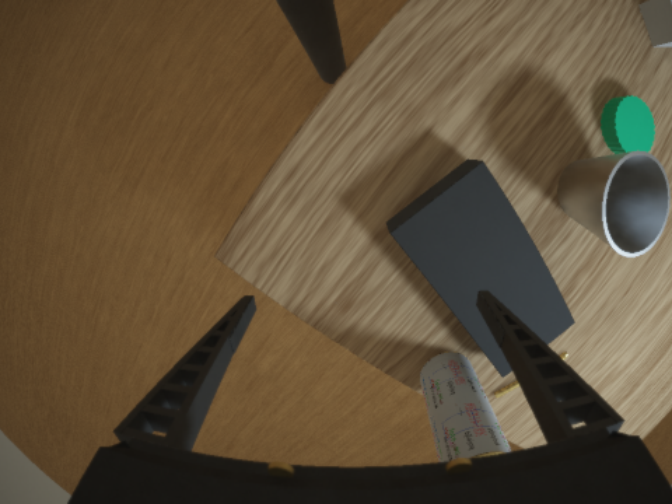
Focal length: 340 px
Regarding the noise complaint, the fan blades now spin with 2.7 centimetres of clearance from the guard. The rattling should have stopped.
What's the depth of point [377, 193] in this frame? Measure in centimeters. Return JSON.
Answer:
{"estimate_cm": 26.1}
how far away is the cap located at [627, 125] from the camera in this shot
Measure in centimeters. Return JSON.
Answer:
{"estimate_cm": 20}
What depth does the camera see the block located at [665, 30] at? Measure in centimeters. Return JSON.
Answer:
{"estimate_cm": 15.7}
